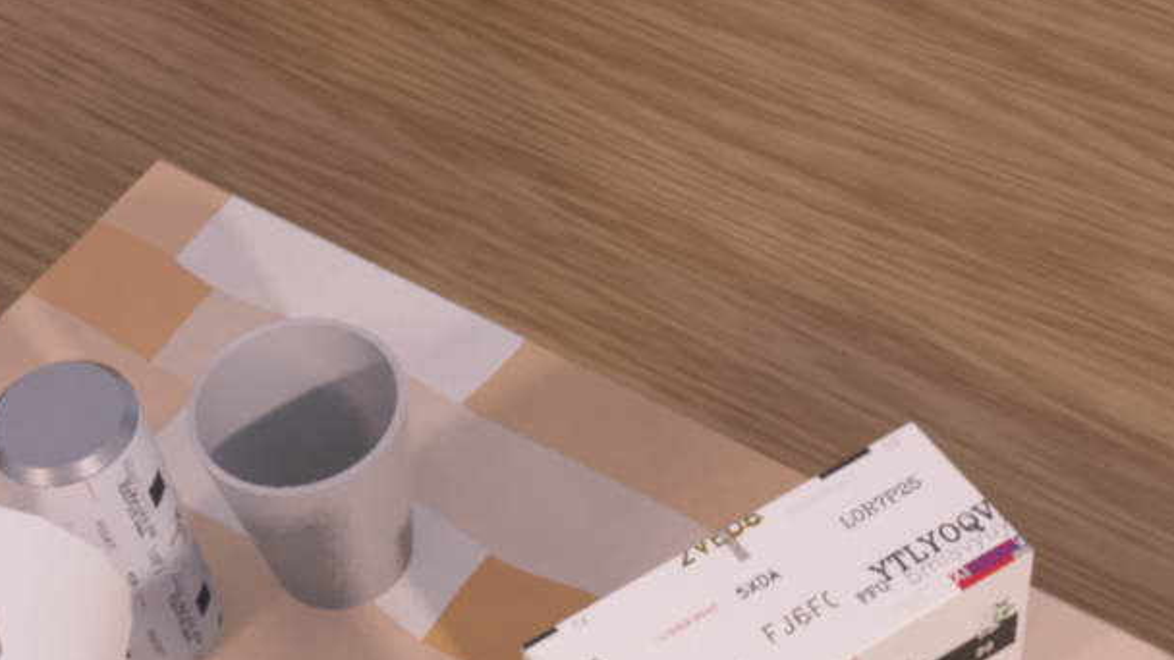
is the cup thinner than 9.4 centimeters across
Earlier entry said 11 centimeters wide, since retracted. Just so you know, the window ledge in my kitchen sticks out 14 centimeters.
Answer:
yes
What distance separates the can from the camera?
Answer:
76.2 centimeters
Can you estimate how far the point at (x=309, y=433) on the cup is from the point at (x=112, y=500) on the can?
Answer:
12.1 centimeters
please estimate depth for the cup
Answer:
86.2 centimeters
